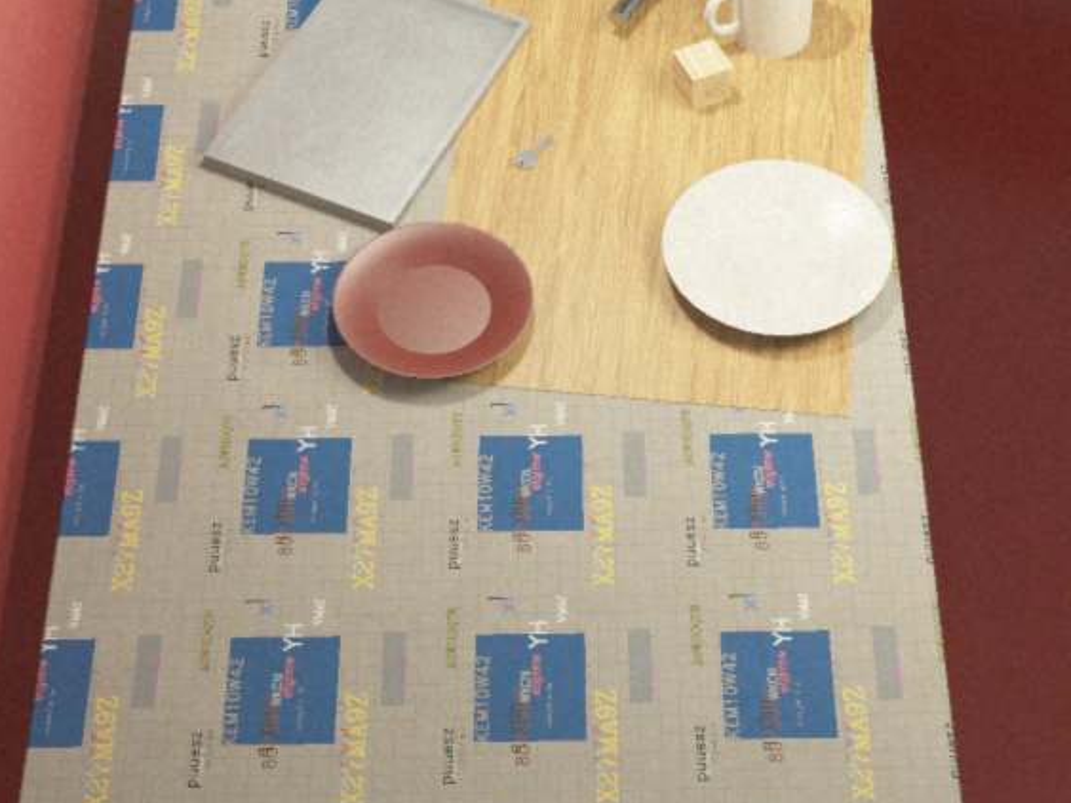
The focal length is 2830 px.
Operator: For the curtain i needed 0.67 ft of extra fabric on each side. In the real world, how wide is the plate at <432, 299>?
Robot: Something like 0.6 ft.
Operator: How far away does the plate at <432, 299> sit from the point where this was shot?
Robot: I'd say 8.3 ft.
